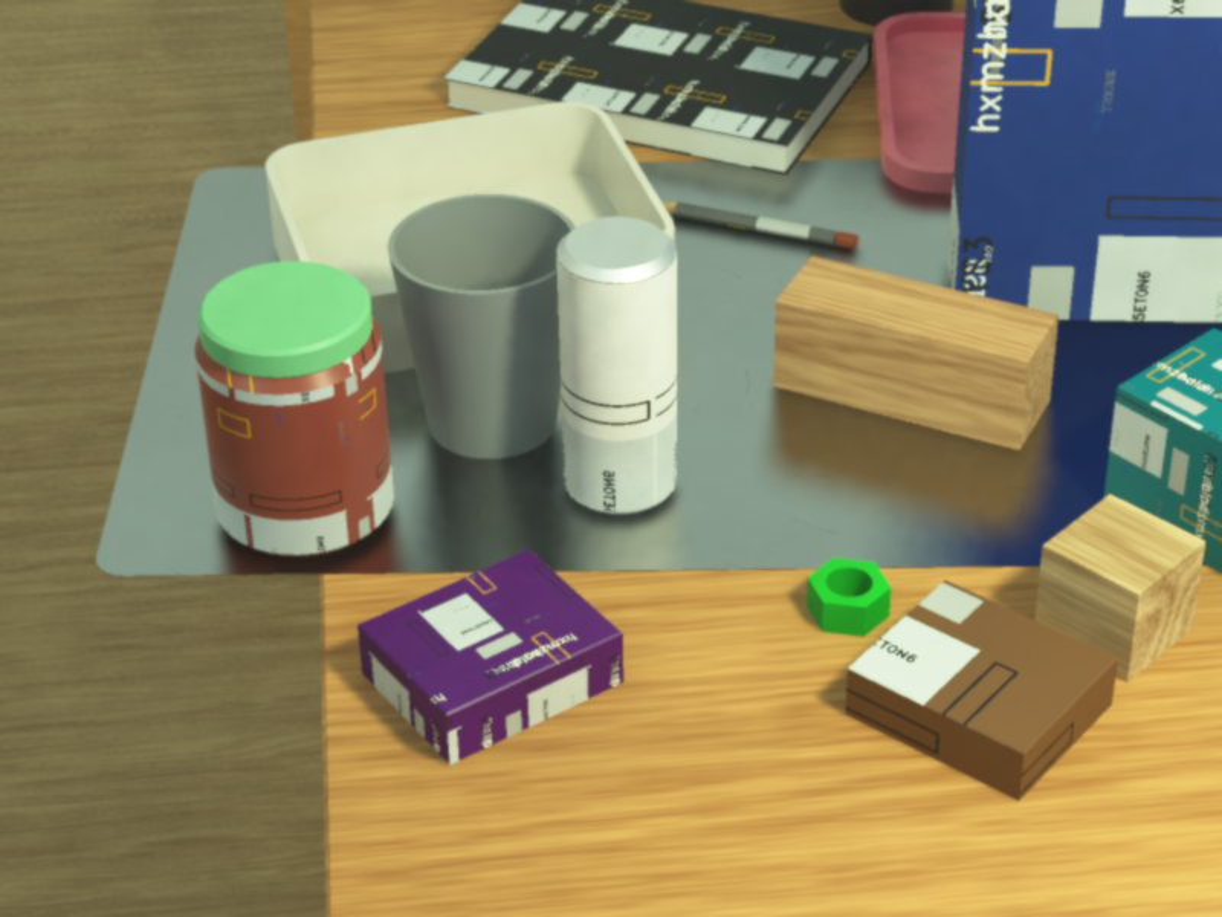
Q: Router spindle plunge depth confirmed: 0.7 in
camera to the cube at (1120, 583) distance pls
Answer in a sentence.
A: The depth at the cube at (1120, 583) is 42.4 in.
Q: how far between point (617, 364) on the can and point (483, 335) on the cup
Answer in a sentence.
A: A string stretched from point (617, 364) on the can to point (483, 335) on the cup would measure 2.9 in.
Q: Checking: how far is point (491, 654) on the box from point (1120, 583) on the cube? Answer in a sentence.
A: Between point (491, 654) on the box and point (1120, 583) on the cube, the distance is 10.4 in.
